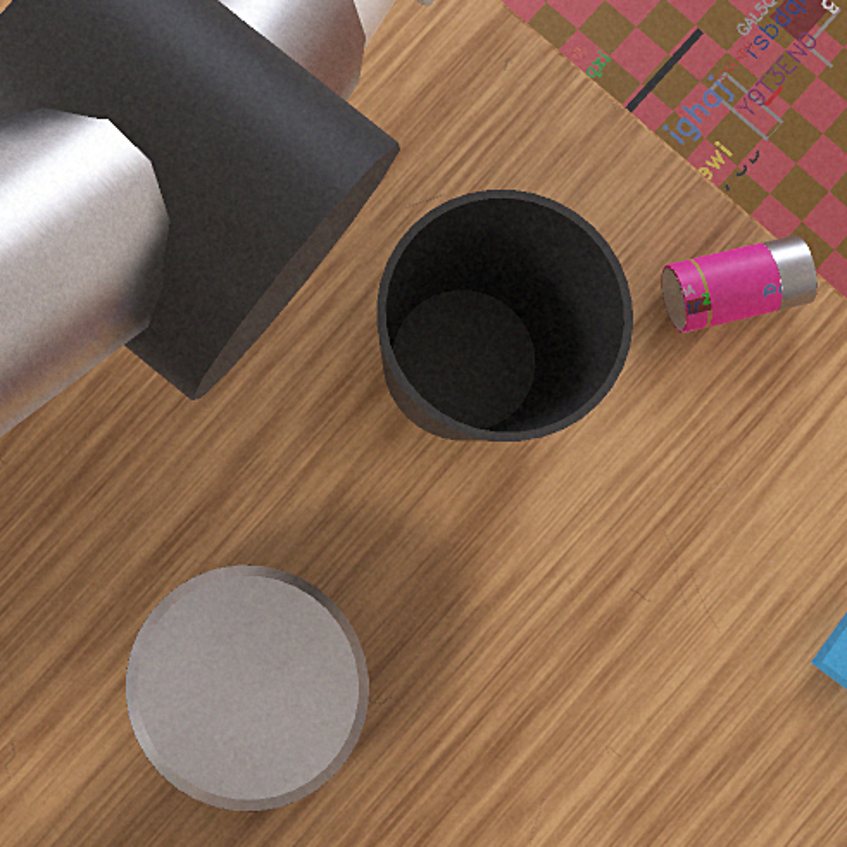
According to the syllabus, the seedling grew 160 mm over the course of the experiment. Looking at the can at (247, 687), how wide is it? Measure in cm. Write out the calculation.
Depth: about 71.1 cm
Opposite edges: (126, 688), (368, 688)
Apparent size = 368 - 126 = 242 px
Focal length: about 2050 px
Actual size = depth * apparent size / focal length = 71.1 * 242 / 2050 = 8.4 cm
